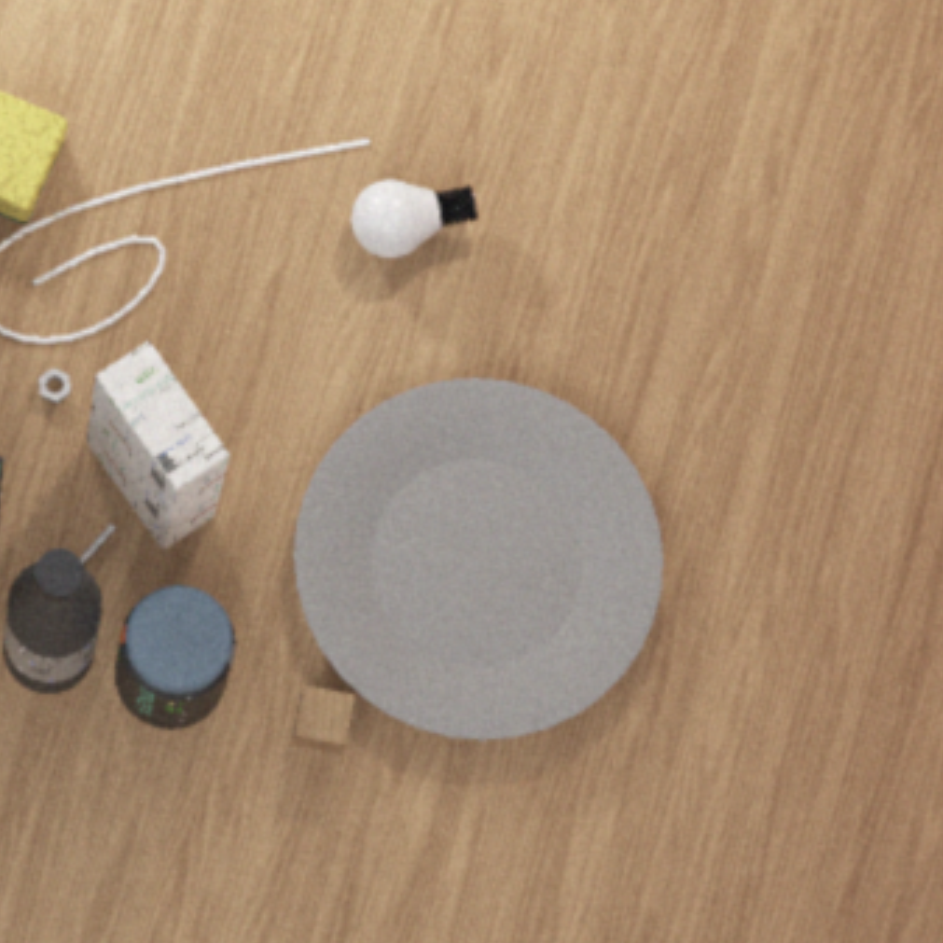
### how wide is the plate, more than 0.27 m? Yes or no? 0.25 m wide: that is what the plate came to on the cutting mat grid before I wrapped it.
no

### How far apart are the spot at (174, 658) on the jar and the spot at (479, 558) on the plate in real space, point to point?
0.27 m

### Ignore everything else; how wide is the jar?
0.07 m

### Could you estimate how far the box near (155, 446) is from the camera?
3.73 m

